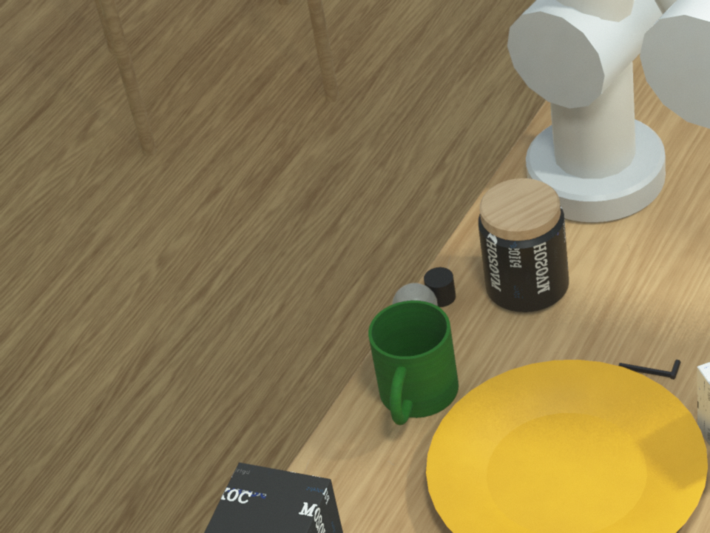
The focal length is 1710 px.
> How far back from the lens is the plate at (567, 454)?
Relative to the camera, the plate at (567, 454) sits at a depth of 1.47 meters.
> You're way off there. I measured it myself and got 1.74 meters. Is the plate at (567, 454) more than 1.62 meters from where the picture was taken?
Yes
